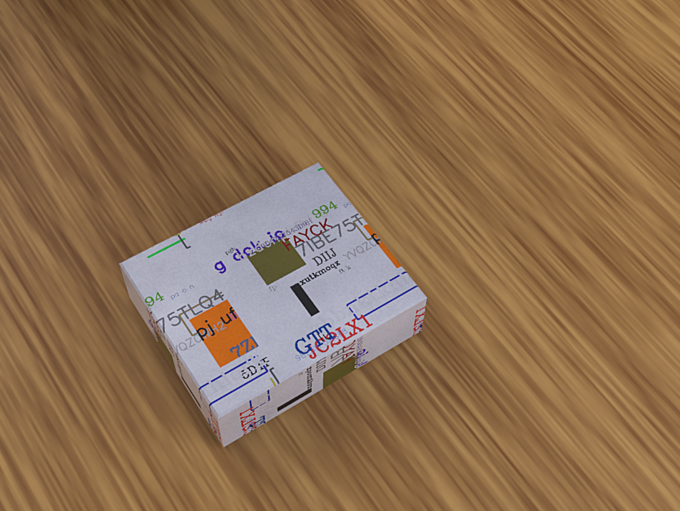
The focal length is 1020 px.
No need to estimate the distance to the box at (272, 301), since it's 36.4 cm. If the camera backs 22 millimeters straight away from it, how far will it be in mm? 386
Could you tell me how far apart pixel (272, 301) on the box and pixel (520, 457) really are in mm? 103
